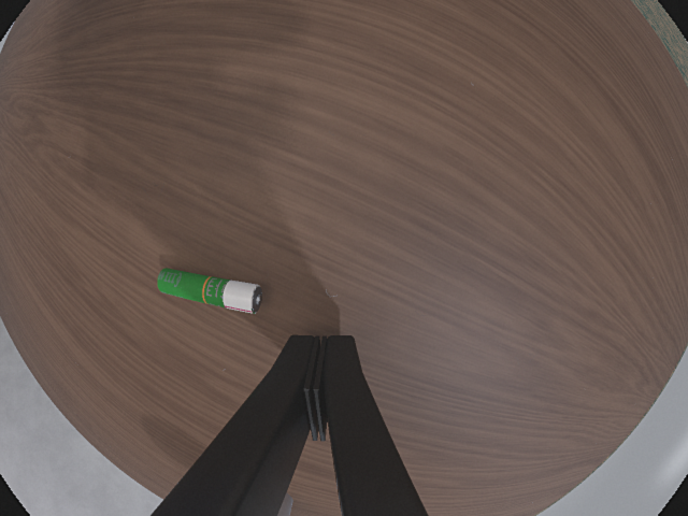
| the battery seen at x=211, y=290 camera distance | 8 cm. |
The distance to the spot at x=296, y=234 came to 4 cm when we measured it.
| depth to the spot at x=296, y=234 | 4 cm. |
